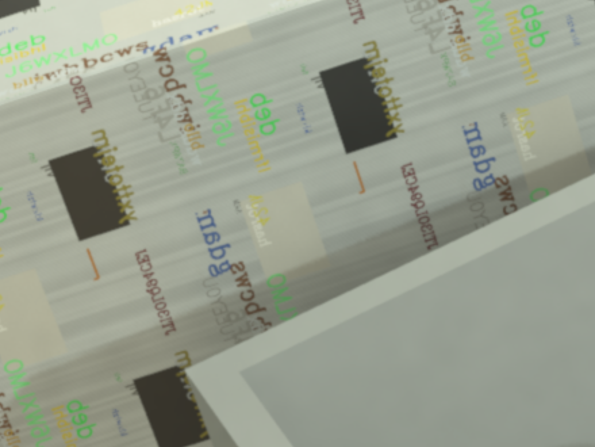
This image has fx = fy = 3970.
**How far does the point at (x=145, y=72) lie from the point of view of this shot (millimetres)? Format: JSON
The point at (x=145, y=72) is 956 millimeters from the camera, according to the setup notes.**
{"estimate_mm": 956}

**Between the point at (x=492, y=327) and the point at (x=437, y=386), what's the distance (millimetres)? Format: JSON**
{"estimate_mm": 20}

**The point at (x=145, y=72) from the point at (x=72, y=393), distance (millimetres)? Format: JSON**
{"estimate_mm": 94}

